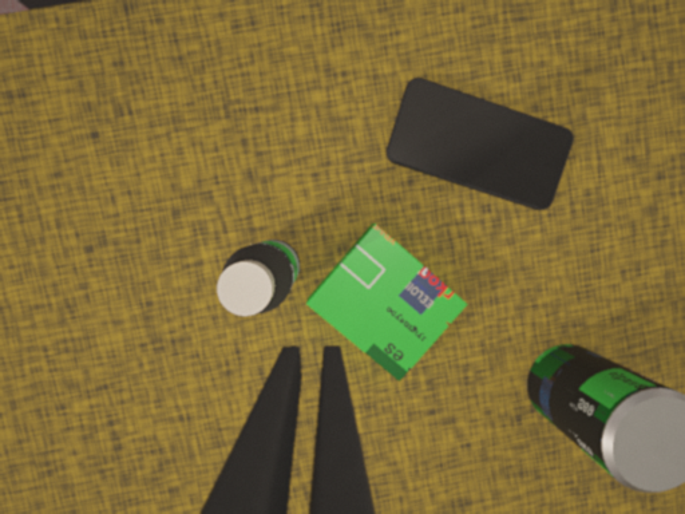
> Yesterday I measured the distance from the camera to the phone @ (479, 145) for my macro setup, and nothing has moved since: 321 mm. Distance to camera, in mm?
321 millimeters
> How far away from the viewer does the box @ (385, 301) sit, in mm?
310 millimeters
